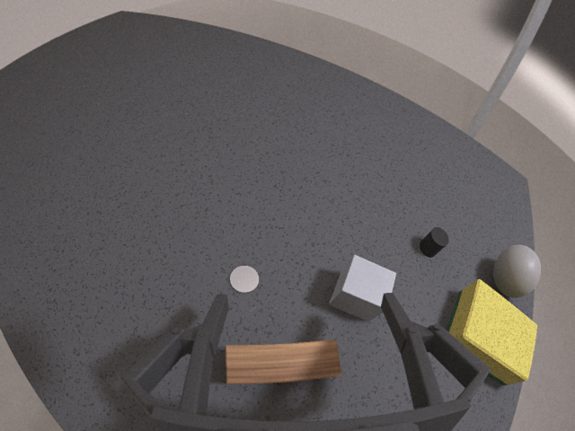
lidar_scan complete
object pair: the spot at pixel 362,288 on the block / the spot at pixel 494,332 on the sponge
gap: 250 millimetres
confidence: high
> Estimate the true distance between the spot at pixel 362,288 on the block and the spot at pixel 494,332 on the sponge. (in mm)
250 millimetres
